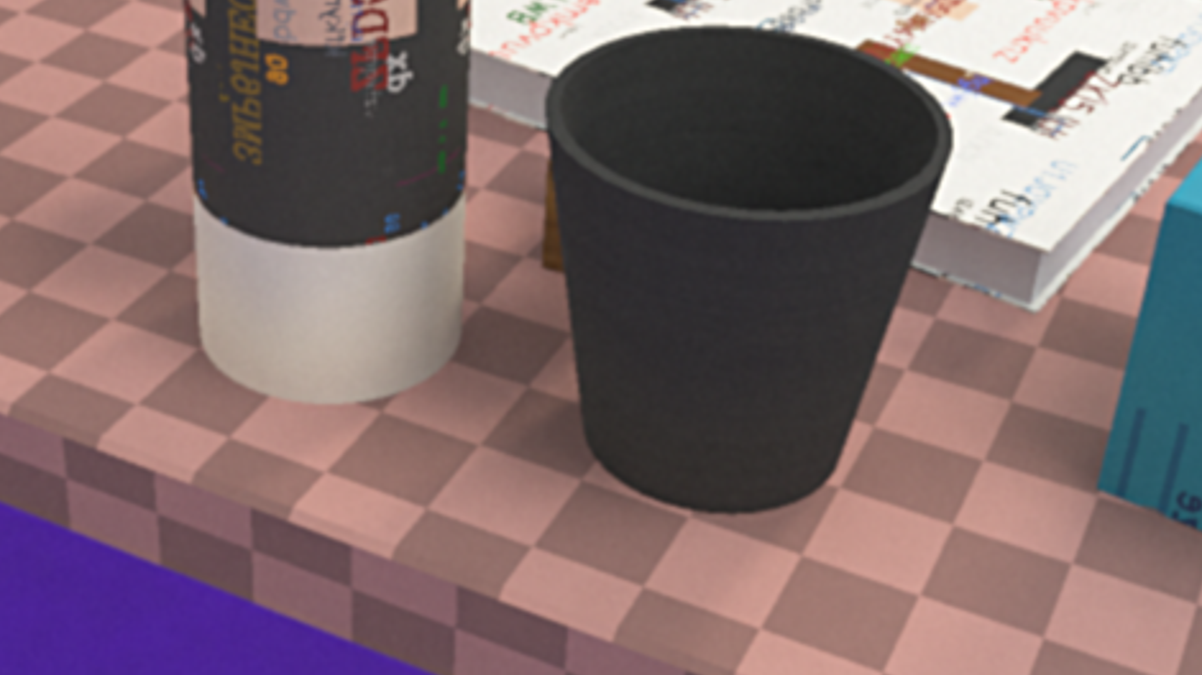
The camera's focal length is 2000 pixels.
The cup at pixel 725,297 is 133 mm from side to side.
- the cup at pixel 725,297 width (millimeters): 133
